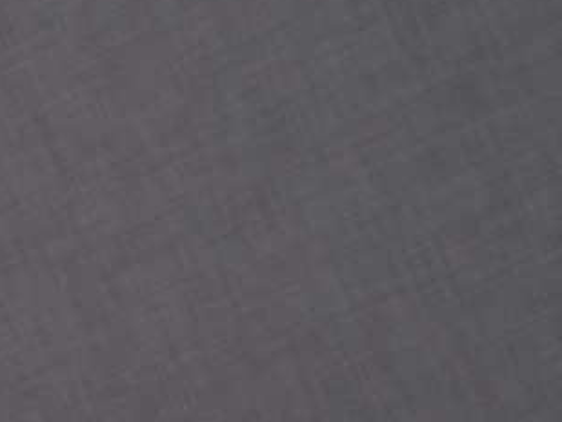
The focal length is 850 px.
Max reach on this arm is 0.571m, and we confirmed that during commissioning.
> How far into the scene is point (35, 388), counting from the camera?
0.148m
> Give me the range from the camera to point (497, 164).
0.146m
